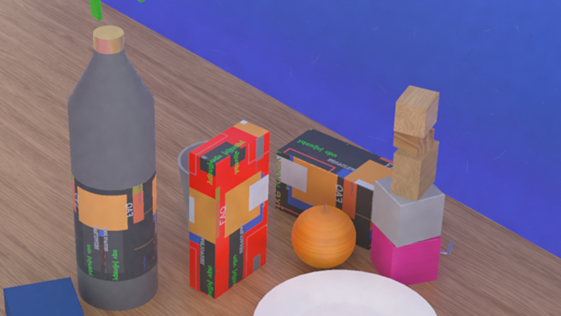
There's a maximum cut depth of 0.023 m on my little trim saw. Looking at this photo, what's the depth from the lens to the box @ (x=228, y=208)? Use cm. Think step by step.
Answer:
True size ≈ 18.1 cm
Edges: (229, 128), (229, 289)
Size in the image = 289 − 128 = 161 px
Focal length ≈ 1490 px
Depth = focal length × true size ÷ size in the image = 1490 × 18.1 ÷ 161 = 167.5 cm
